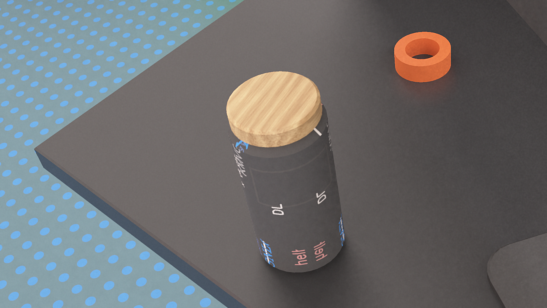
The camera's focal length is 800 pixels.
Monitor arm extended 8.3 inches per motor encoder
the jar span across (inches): 2.6
